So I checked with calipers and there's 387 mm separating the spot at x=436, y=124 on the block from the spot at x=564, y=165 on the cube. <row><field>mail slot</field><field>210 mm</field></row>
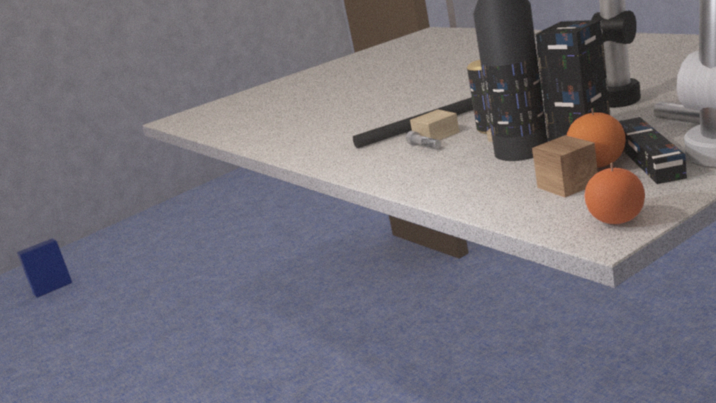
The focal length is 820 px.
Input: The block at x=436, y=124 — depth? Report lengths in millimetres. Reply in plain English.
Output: 1448 mm.
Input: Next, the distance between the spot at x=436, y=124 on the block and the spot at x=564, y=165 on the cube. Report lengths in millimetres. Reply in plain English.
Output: Straight line: 387 mm.
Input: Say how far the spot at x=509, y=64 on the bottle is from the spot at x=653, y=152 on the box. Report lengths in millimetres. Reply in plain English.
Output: Straight line: 255 mm.
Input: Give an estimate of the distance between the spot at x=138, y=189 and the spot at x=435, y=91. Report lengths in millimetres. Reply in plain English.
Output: I get 2863 mm.
